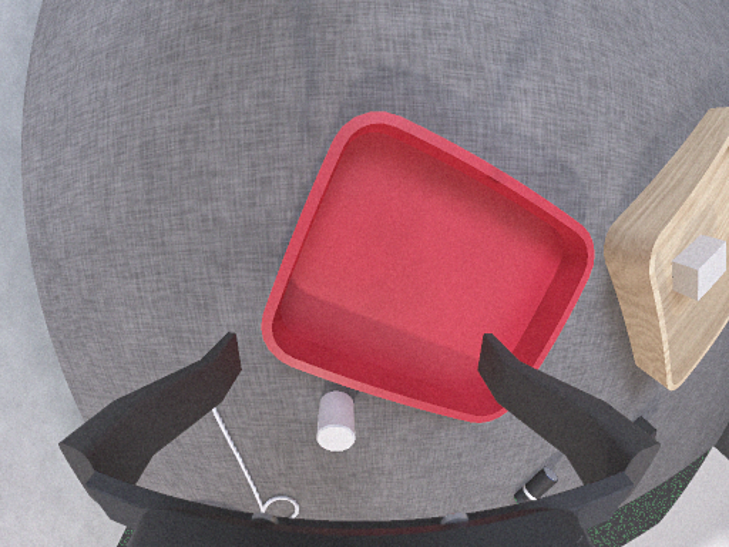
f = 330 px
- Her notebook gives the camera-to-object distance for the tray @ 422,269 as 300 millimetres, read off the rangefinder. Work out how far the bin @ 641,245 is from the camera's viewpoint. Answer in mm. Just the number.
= 250
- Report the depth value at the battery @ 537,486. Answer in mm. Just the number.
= 378
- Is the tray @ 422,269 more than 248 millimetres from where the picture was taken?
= yes
